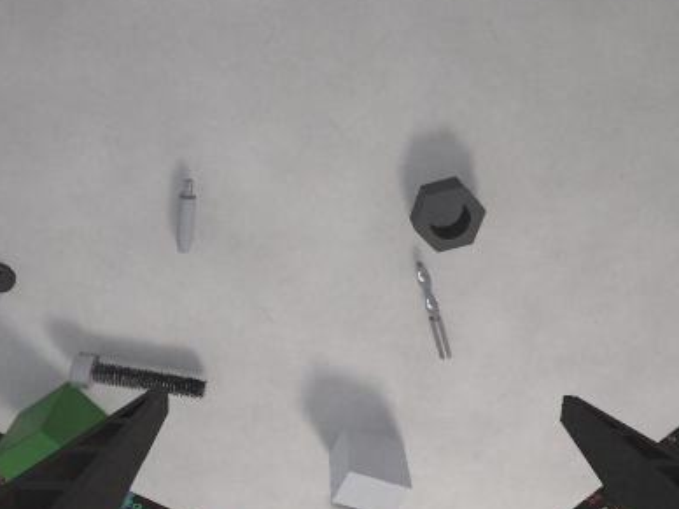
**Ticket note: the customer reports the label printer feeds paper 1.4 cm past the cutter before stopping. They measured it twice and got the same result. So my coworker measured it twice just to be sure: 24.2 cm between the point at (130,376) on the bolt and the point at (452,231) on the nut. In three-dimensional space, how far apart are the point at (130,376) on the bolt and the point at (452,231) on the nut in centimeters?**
24.2

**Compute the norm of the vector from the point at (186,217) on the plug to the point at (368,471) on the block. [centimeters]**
21.9

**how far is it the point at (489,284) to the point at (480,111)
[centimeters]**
11.8

